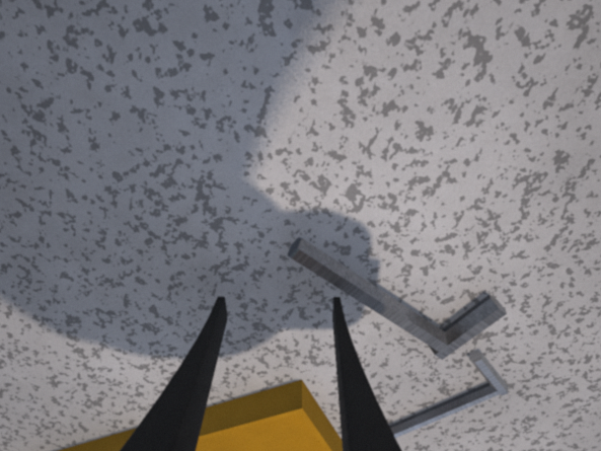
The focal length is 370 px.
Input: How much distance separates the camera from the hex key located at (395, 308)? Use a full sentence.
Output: Along the camera's viewing axis, the hex key located at (395, 308) is 13 cm out.
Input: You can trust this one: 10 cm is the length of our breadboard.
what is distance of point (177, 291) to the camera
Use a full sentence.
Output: The depth of point (177, 291) is 13.3 cm.
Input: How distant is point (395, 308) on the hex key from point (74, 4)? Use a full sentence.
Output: Between point (395, 308) on the hex key and point (74, 4), the distance is 12.7 cm.
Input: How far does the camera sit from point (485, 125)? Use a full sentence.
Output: The camera sees point (485, 125) at a depth of 10.4 cm.
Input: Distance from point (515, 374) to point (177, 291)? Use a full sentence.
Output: In the real scene, point (177, 291) and point (515, 374) are separated by 14 cm, point to point.
